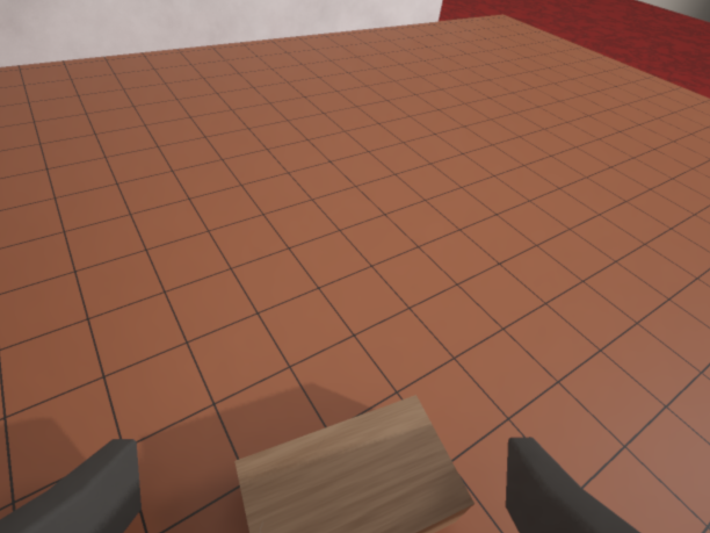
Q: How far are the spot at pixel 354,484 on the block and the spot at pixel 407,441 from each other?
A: 2 cm
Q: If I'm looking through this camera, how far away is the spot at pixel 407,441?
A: 12 cm
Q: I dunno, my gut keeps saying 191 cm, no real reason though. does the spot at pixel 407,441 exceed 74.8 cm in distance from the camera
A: nope
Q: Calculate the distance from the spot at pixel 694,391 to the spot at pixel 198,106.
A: 32.2 cm
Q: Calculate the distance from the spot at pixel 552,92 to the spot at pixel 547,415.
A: 32.5 cm
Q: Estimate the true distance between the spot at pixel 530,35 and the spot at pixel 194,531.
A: 57.3 cm
